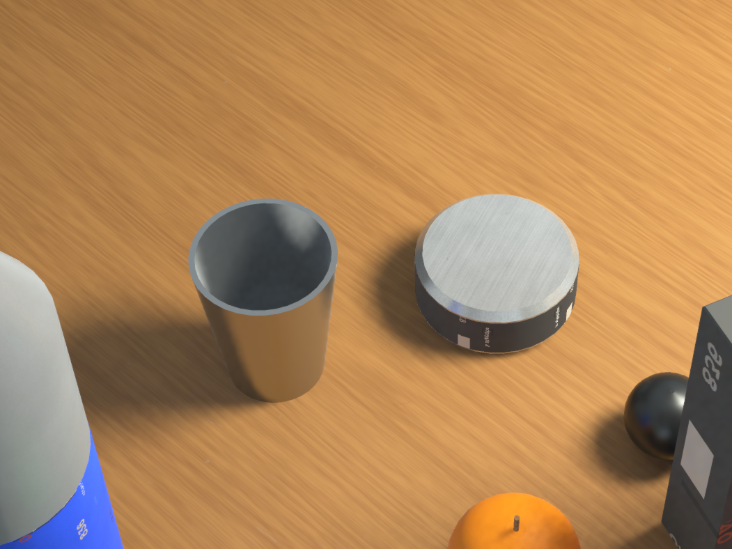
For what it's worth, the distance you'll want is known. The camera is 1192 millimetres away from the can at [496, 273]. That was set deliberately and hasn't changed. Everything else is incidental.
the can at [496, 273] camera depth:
1192 millimetres.
